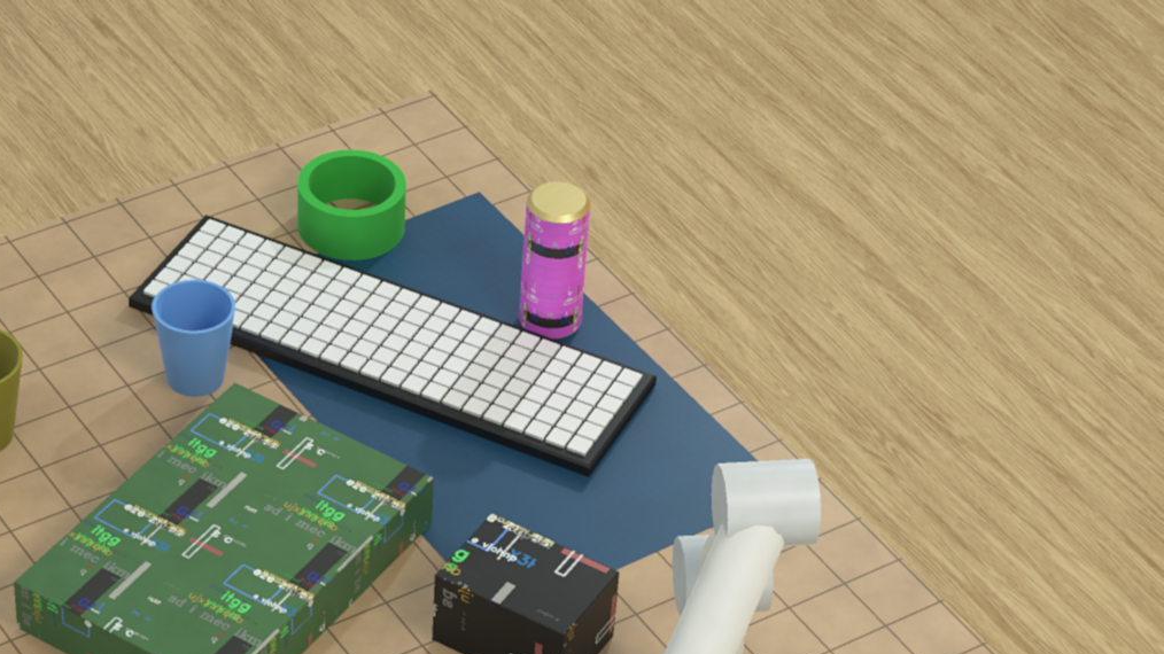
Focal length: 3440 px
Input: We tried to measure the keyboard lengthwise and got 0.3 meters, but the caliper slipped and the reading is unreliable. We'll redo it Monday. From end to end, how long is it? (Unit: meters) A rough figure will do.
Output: 0.4 meters
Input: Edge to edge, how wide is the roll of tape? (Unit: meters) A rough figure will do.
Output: 0.1 meters
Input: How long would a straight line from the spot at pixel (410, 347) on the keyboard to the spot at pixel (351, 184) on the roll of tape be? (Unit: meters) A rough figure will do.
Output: 0.2 meters
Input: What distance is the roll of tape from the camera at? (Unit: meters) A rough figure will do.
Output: 3 meters
